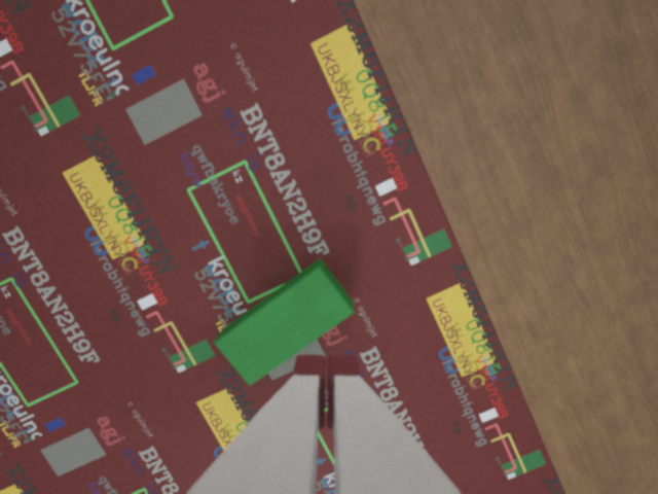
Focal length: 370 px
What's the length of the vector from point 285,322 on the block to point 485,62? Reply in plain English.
~89.5cm

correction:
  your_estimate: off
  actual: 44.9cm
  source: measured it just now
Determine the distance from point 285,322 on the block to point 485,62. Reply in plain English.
From what you told me, 44.9cm.

